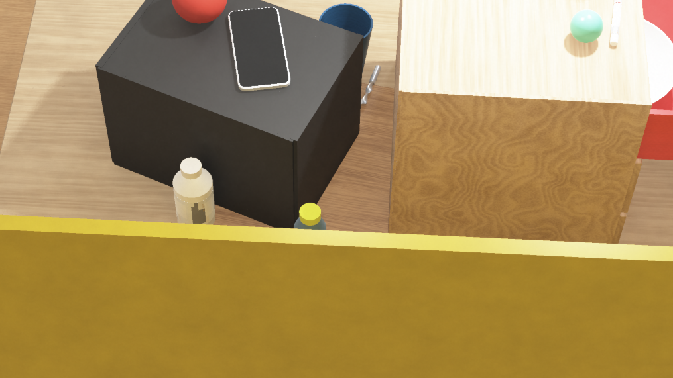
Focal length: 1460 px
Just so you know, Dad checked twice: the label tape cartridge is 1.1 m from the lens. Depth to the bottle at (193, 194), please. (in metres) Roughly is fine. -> Roughly 2.1 m
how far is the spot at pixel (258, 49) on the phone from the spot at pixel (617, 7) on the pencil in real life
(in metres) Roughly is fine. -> Roughly 0.5 m
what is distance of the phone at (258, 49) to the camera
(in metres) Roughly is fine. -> Roughly 2.1 m
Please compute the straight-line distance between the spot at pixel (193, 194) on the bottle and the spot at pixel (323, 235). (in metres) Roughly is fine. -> Roughly 0.5 m
